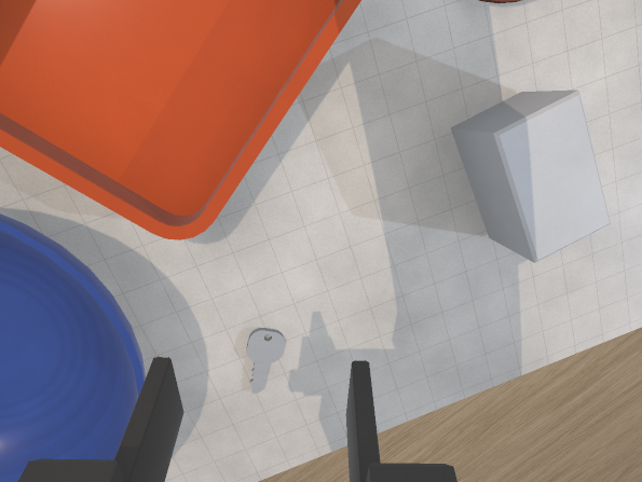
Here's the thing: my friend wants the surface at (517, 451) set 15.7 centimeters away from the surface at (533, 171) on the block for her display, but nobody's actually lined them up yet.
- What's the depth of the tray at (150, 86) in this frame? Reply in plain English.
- It's roughly 19.3 centimeters from the lens.
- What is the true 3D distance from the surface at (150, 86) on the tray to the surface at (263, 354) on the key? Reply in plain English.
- About 14 centimeters, straight-line.
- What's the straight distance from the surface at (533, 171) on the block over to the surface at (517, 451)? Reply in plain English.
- Roughly 125.7 centimeters.
